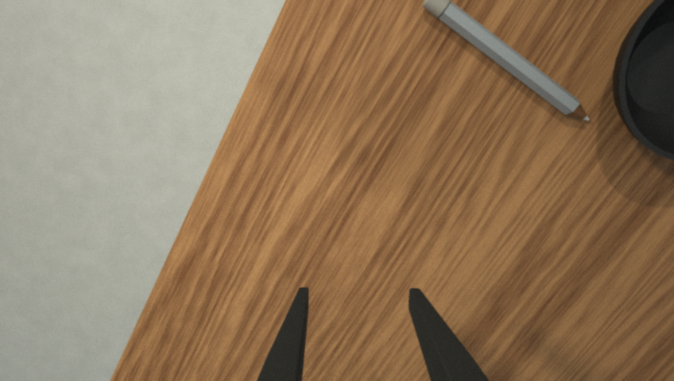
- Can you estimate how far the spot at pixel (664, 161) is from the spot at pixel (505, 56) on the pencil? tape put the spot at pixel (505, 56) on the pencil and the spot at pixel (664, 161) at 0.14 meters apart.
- 0.14 meters.
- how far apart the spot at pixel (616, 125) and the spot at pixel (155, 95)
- 1.301 meters.
